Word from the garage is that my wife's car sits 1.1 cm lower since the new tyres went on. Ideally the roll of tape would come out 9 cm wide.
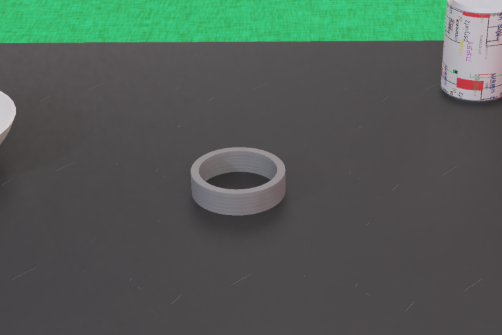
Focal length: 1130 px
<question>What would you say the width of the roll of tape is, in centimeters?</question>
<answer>roughly 8.9 cm</answer>
